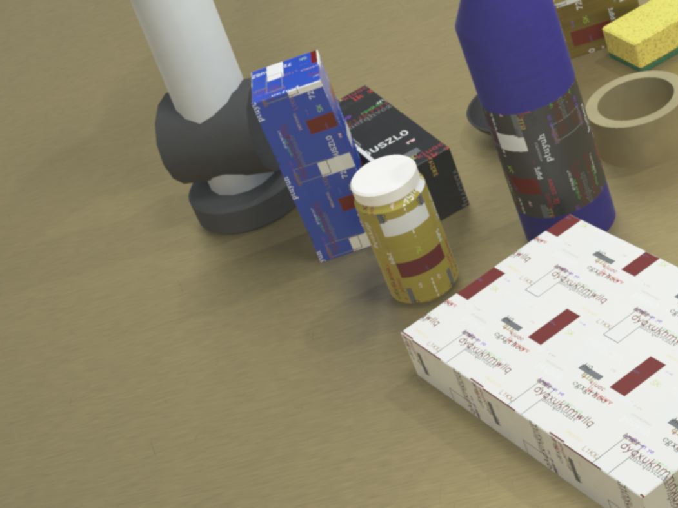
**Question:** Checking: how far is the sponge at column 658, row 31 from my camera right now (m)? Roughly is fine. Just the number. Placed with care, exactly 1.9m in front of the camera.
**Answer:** 1.9

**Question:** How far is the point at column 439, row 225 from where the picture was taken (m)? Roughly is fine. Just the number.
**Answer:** 1.7

